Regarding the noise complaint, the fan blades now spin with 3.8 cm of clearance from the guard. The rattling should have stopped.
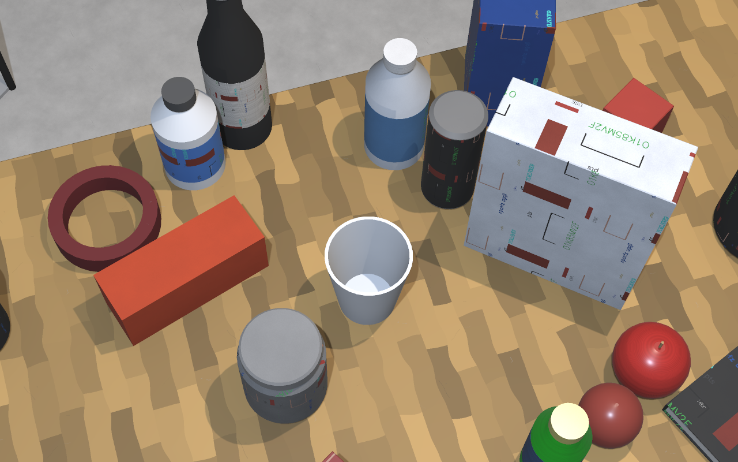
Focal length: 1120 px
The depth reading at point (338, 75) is 227 cm.
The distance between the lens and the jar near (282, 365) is 92 cm.
